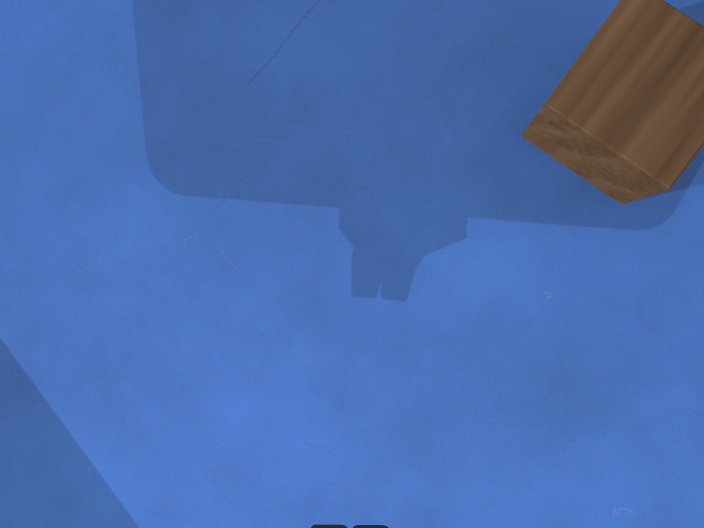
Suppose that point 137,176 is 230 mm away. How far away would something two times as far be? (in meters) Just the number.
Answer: 0.46
